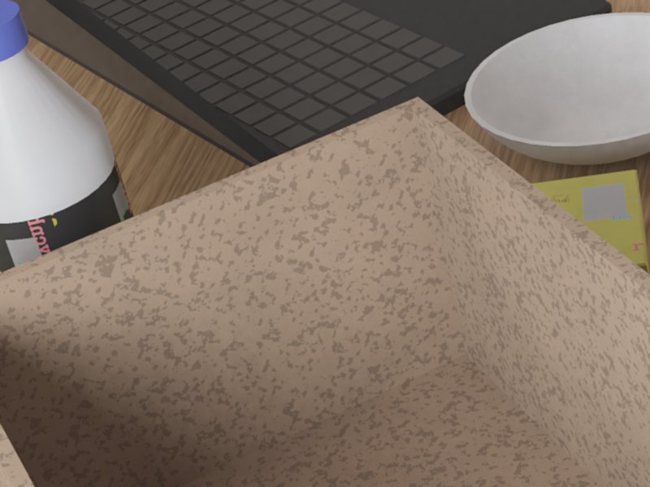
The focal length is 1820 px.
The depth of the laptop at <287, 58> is 98.3 centimetres.
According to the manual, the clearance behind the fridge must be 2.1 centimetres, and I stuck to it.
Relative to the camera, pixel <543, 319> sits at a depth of 64.6 centimetres.
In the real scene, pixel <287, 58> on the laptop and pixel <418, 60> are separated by 7.6 centimetres, point to point.
